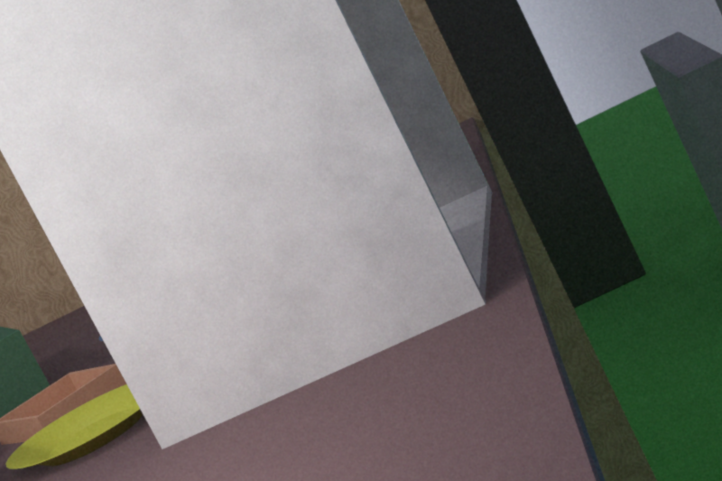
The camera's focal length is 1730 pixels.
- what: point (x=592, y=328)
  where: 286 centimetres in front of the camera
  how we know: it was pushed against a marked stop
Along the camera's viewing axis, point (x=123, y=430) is 121 centimetres out.
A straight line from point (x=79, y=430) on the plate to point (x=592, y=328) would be 169 centimetres long.
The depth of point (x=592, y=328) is 286 centimetres.
